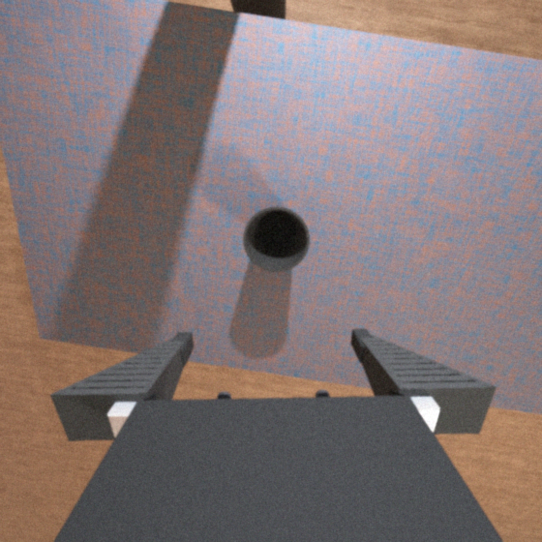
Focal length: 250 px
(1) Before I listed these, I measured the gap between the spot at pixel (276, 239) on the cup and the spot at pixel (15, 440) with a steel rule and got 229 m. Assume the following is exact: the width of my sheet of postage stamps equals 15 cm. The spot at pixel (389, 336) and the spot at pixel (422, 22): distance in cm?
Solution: 102 cm
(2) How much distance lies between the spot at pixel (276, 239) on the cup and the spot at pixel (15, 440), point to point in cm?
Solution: 229 m can't be right. It looks like about 229 cm.
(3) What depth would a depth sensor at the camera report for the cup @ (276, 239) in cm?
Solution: 38 cm
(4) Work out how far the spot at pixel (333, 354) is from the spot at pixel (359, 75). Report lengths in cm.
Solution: 42 cm
